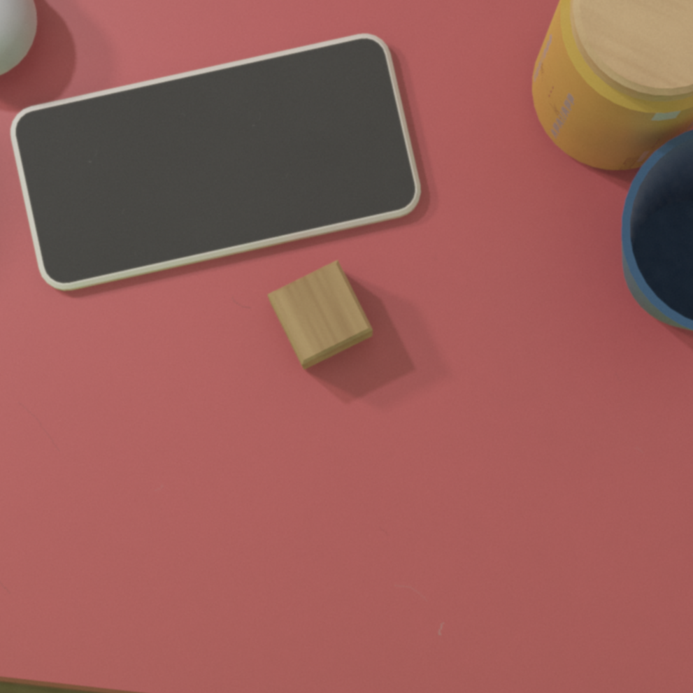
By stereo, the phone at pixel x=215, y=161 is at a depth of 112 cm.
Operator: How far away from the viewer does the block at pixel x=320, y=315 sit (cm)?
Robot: The camera sees the block at pixel x=320, y=315 at a depth of 108.8 cm.
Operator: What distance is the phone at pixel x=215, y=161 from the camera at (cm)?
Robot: Relative to the camera, the phone at pixel x=215, y=161 sits at a depth of 112 cm.
